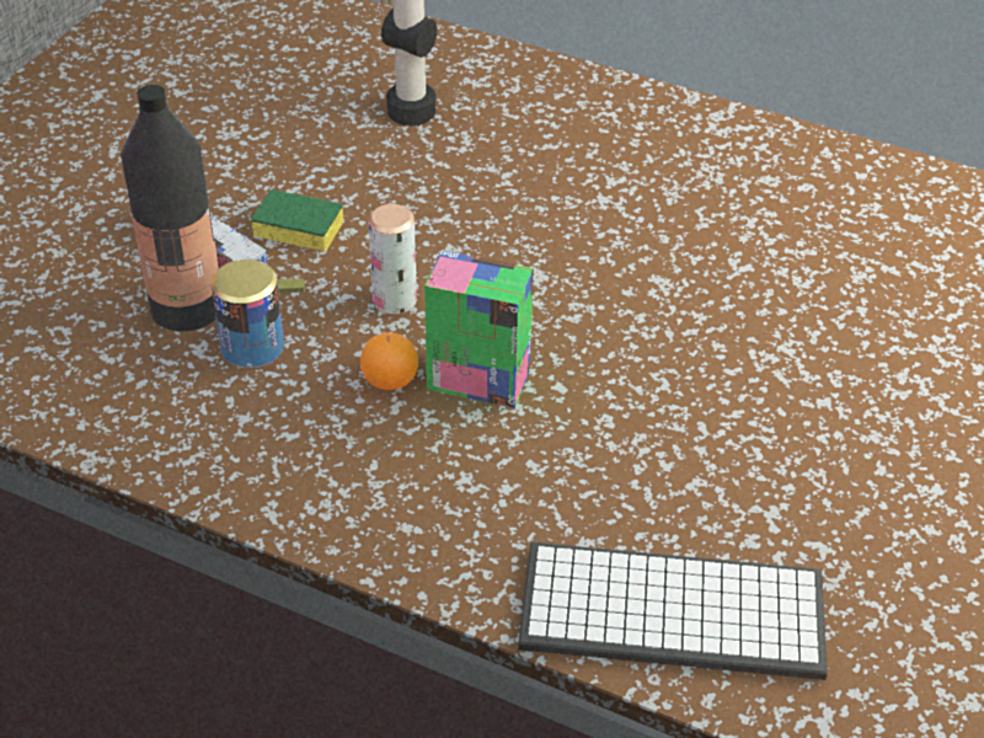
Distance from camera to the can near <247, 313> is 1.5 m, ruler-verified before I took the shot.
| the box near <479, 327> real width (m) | 0.1 |
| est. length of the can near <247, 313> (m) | 0.11 |
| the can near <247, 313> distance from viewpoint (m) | 1.5 |
